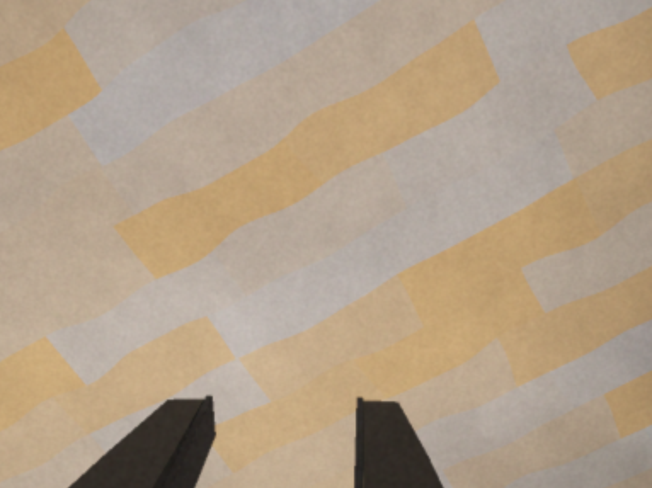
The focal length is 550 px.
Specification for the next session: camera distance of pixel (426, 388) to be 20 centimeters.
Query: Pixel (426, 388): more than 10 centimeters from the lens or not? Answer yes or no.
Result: yes
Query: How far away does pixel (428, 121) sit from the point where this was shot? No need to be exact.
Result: 12 centimeters
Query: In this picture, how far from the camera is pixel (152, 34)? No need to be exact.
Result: 12 centimeters
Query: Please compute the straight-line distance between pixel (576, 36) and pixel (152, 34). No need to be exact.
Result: 9 centimeters
